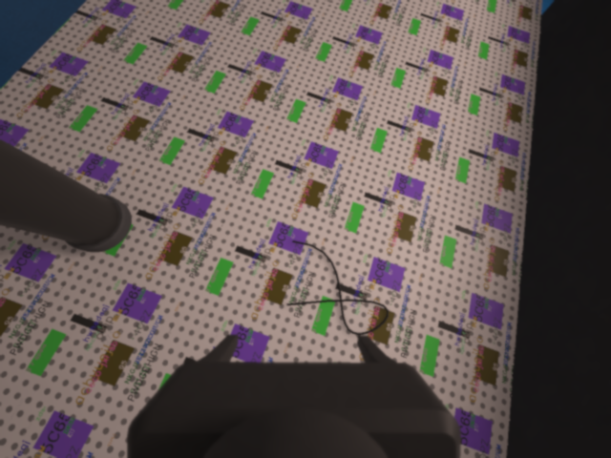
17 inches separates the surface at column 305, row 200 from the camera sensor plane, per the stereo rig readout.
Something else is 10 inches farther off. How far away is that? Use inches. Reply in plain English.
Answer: That comes to 27 inches.
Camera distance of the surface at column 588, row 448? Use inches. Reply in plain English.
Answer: Depth: 17 inches.
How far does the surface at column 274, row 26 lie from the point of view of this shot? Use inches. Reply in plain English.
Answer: The depth is 22 inches.
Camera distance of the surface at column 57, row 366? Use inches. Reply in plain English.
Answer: 13 inches.
